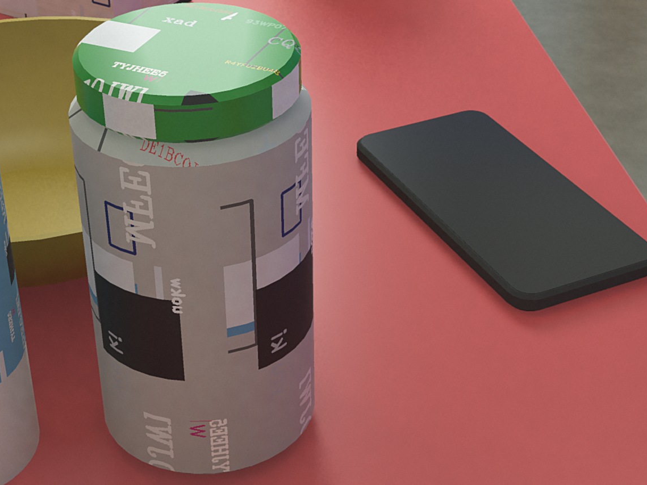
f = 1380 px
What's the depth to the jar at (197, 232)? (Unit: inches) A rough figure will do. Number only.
16

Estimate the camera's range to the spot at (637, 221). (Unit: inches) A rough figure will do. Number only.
23

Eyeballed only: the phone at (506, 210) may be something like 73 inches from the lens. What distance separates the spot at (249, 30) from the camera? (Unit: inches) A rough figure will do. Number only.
16

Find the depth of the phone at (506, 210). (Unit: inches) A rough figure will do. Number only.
23

